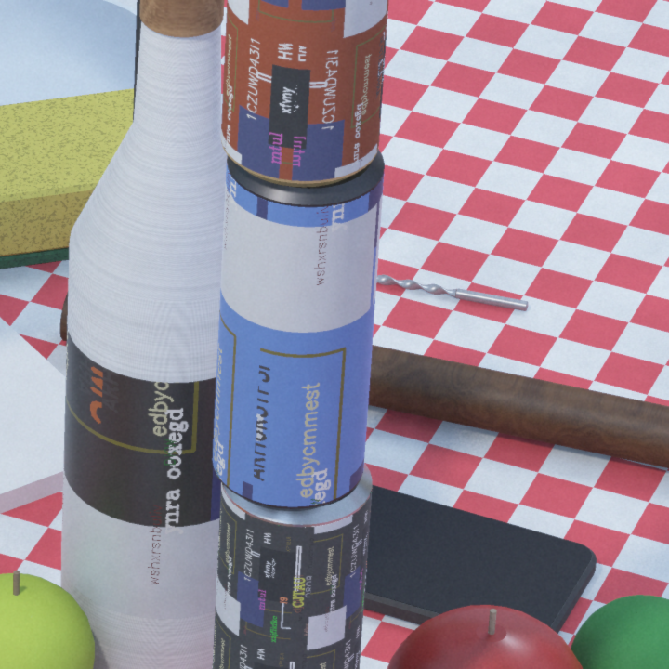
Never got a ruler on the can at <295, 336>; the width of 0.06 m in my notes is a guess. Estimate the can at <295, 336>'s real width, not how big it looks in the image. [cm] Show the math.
Depth ≈ 167.4 cm
Opposite edges: (219, 324), (372, 331)
Span in pixels = √((372 − 219)² + (331 − 324)²) = 153 px
Focal length ≈ 4910 px
True span = depth × span in pixels ÷ focal length = 167.4 × 153 ÷ 4910 = 5.2 cm
